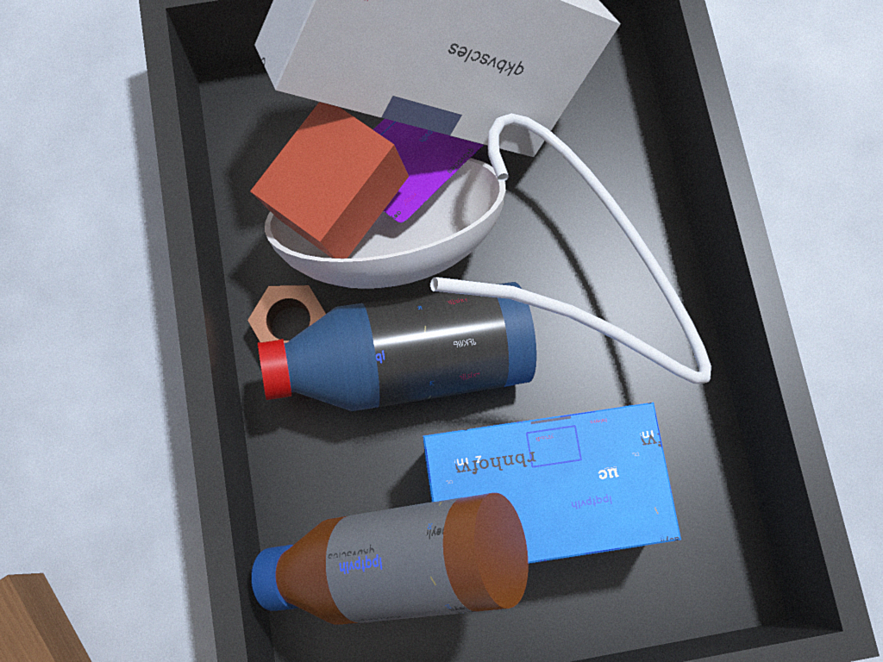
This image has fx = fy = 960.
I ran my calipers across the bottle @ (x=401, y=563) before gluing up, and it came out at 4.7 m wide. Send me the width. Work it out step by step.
4.7 m can't be right, so I'll go by the picture.
Depth ≈ 42.2 cm
Edge pixels: (381, 510), (397, 619)
Size in the image = √((397 - 381)² + (619 - 510)²) = 110 px
True size = depth · size in the image / focal length = 42.2 · 110 / 960 = 4.8 cm
